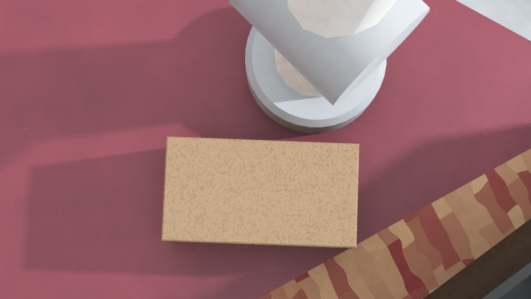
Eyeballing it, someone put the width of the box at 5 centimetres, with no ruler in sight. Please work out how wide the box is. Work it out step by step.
Distance ≈ 52.2 cm
Edges: (258, 244), (262, 140)
Size in the image = √((262 - 258)² + (244 - 140)²) = 104 px
Focal length ≈ 930 px
Physical size = distance · size in the image / focal length = 52.2 · 104 / 930 = 5.8 cm
